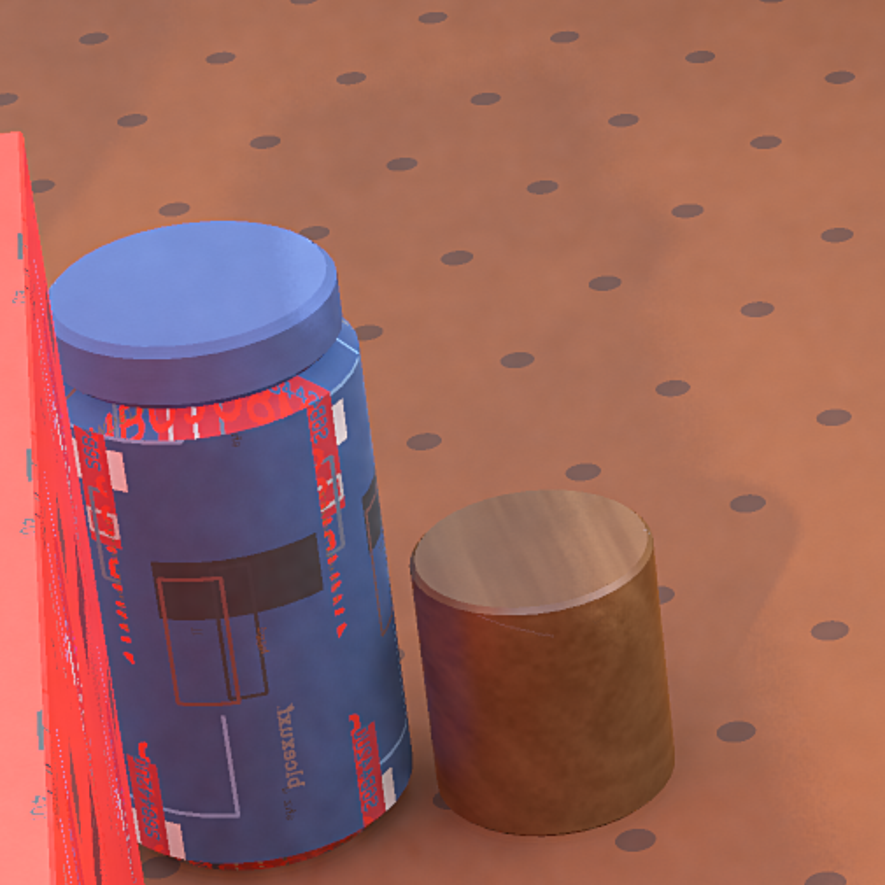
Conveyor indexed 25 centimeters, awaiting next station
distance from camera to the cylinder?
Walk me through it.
True span ≈ 5.3 cm
Endpoints: (425, 677), (663, 648)
Span in pixels = √((663 - 425)² + (677 - 648)²) = 240 px
Focal length ≈ 4720 px
Distance = focal length · true span / span in pixels = 4720 · 5.3 / 240 = 104.2 cm
